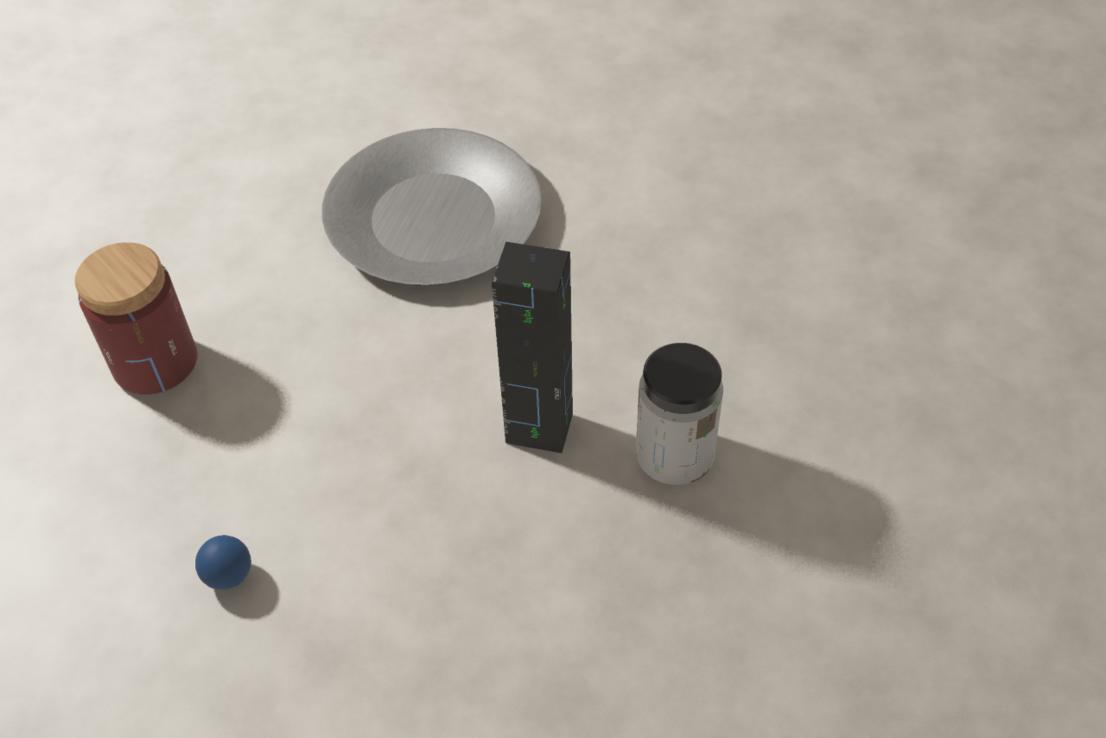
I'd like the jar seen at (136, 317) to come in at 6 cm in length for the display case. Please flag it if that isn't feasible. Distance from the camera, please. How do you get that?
Real size: about 12.4 cm
Edge pixels: (106, 245), (164, 390)
Apparent size = sqrt((164 - 106)^2 + (390 - 245)^2) = 156 px
Focal length: about 1320 px
Distance from the camera = focal length * real size / apparent size = 1320 * 12.4 / 156 = 104.9 cm
